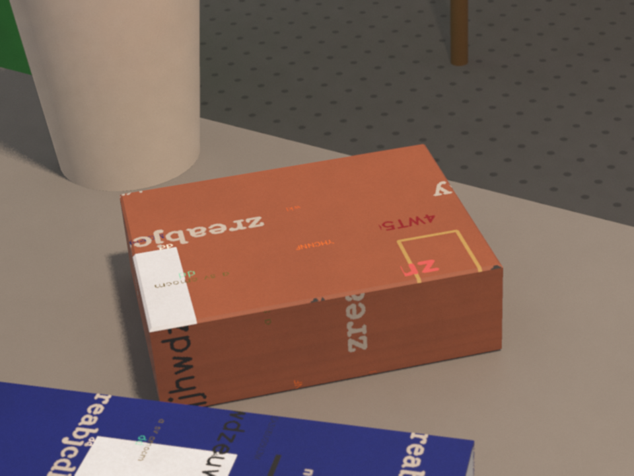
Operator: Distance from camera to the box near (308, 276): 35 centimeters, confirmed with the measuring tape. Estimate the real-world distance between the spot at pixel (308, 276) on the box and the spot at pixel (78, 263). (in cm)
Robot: I get 9.3 centimeters.
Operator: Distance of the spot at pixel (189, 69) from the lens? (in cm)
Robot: It's 43.7 centimeters away.
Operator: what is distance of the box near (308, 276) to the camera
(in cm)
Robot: Using the given value, 35 centimeters.
